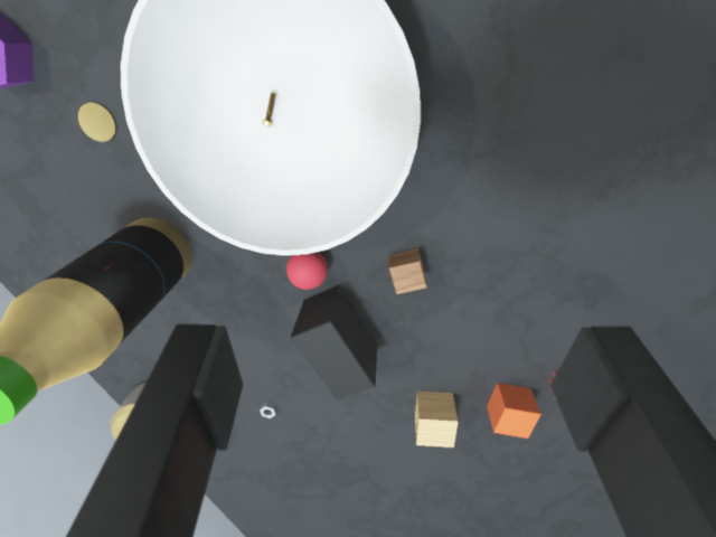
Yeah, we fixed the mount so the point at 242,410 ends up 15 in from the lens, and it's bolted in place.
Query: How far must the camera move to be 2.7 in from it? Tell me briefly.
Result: That would be 12.3 in.
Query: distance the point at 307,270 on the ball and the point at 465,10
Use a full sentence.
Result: A string stretched from the point at 307,270 on the ball to the point at 465,10 would measure 7 in.
